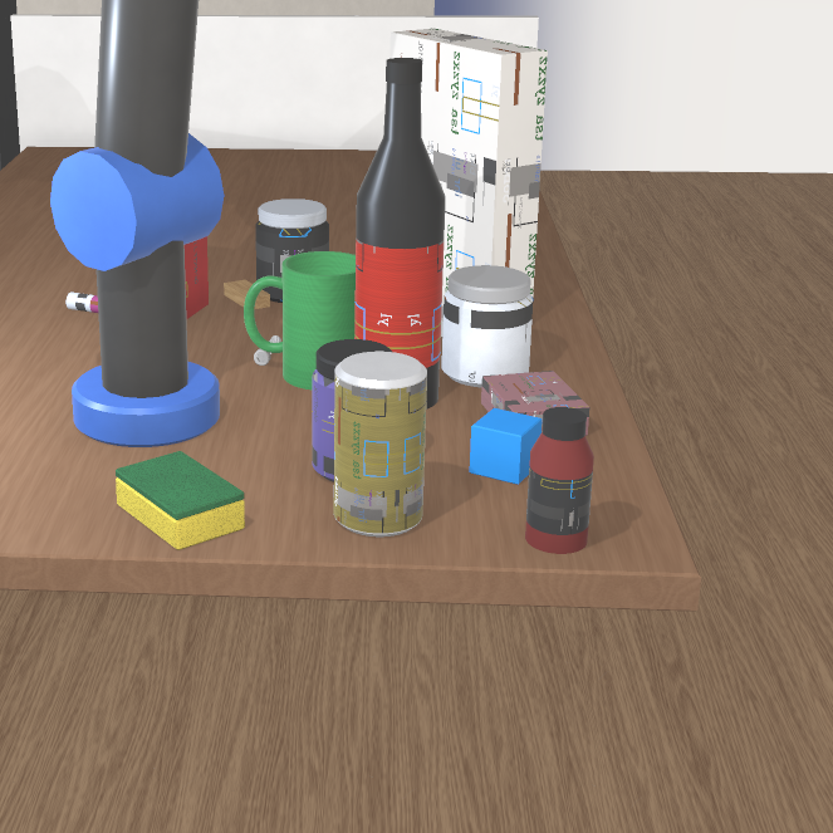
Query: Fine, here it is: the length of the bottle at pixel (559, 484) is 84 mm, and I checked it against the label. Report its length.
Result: 84 mm
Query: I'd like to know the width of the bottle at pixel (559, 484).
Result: About 34 mm
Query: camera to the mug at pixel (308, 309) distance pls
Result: About 1018 mm
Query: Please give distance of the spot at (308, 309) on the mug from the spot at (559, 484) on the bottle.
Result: About 286 mm
